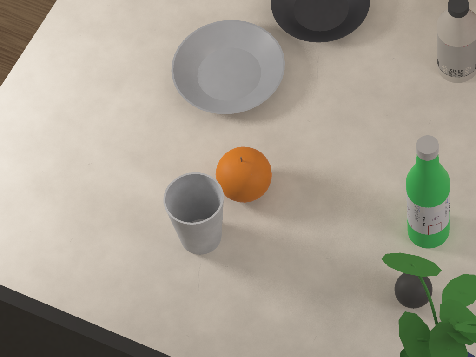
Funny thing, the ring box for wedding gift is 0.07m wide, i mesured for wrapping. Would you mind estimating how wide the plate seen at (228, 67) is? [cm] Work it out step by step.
Depth ≈ 316.2 cm
Edge pixels: (171, 67), (284, 67)
Size in the image = 284 − 171 = 113 px
Focal length ≈ 2090 px
Actual size = depth × size in the image ÷ focal length = 316.2 × 113 ÷ 2090 = 17.1 cm
